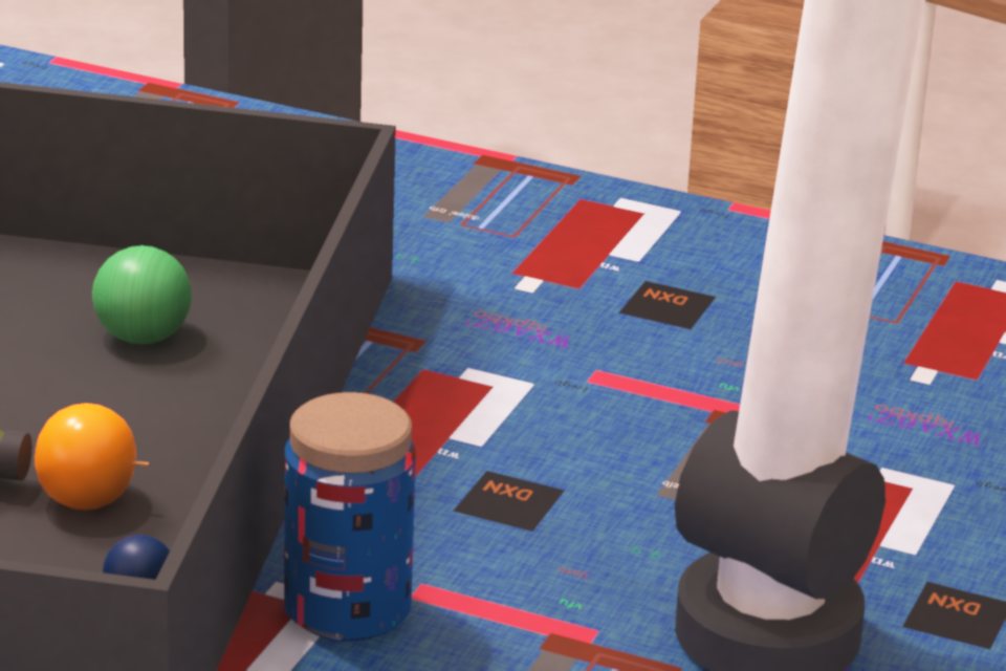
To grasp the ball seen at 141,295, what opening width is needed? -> around 0.07 m
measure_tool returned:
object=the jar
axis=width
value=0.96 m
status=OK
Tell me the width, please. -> Roughly 0.07 m. The 0.96 m figure must have the wrong number or unit.
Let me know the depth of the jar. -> around 1.76 m
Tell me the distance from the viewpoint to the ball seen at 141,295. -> around 2.06 m
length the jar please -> around 0.14 m
